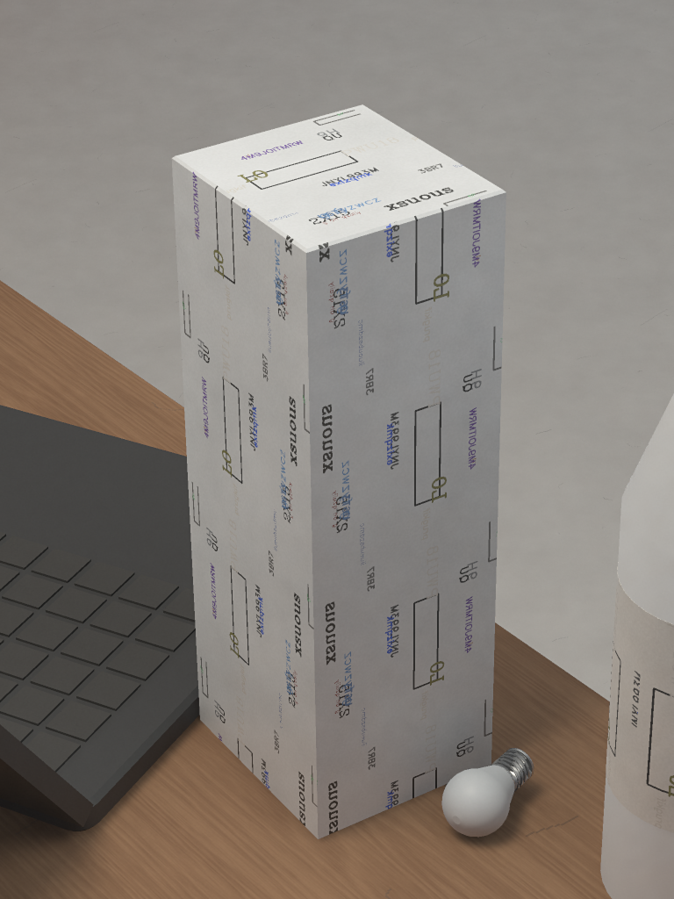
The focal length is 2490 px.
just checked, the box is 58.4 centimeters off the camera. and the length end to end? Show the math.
Distance ≈ 58.4 cm, as given
Endpoints: (335, 112), (371, 815)
Size in the image = √((371 - 335)² + (815 - 112)²) = 704 px
Physical size = distance · size in the image / focal length = 58.4 · 704 / 2490 = 16.5 cm
